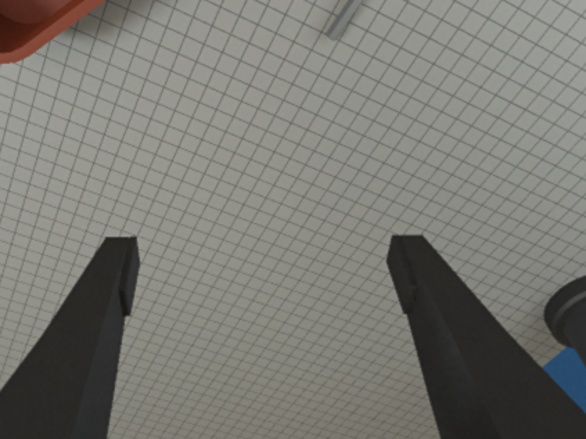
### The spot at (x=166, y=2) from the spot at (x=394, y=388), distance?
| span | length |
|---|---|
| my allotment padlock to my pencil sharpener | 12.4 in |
18.8 in.

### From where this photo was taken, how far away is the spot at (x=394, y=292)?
22 in.

